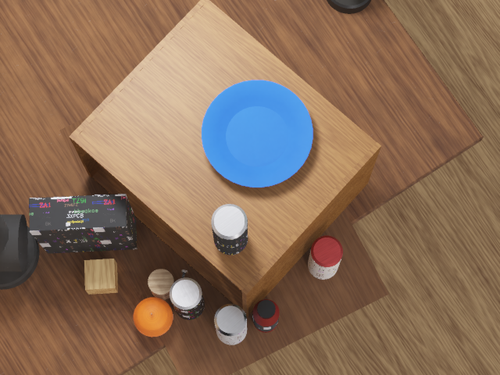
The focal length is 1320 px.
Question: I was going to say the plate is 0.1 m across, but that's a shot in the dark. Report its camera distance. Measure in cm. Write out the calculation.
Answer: True size ≈ 17.4 cm
Edge pixels: (201, 133), (312, 133)
Apparent size = 312 - 201 = 111 px
Depth = focal length * true size / apparent size = 1320 * 17.4 / 111 = 206.9 cm
